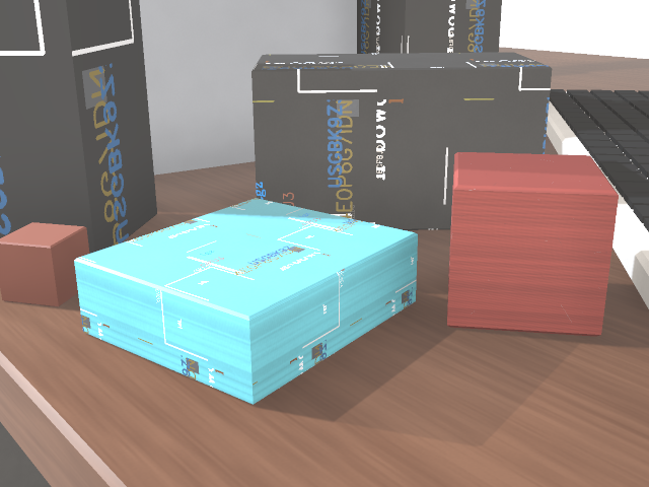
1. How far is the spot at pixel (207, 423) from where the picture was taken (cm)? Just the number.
20.1
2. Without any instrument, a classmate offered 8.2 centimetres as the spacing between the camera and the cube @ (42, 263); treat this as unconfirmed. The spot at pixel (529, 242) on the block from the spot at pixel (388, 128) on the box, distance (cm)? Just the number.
11.3
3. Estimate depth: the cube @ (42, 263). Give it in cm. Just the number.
26.6
